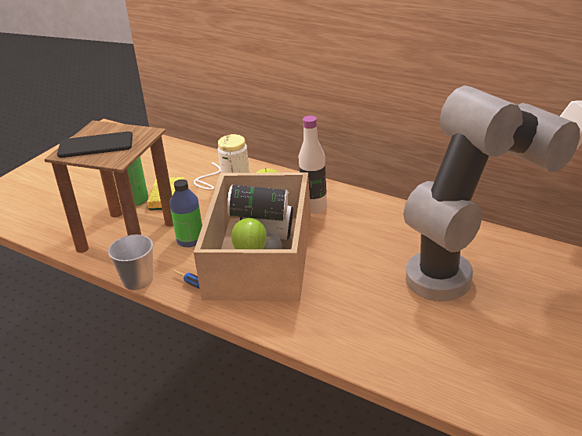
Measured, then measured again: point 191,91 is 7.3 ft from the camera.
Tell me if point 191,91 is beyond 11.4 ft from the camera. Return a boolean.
false
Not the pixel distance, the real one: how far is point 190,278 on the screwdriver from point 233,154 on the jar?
1.3 ft
